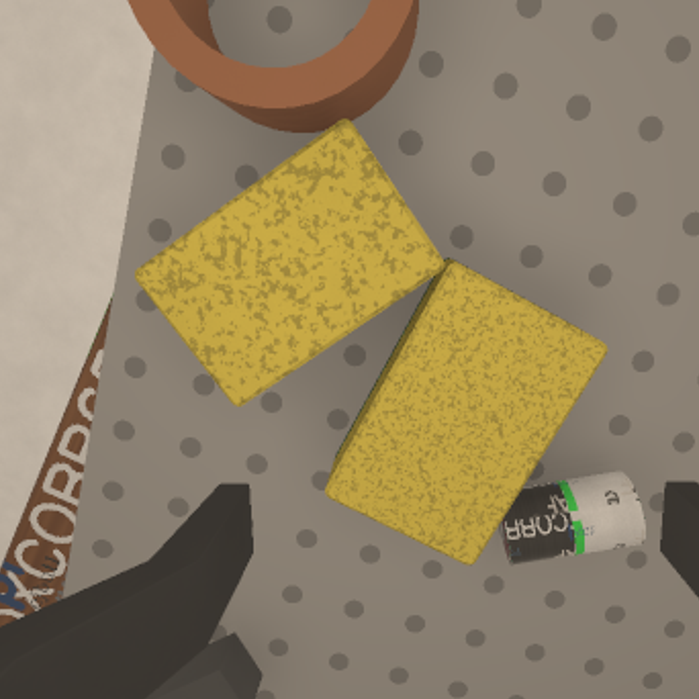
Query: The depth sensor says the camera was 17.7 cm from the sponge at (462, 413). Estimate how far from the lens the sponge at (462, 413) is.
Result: The depth of the sponge at (462, 413) is 17.7 cm.
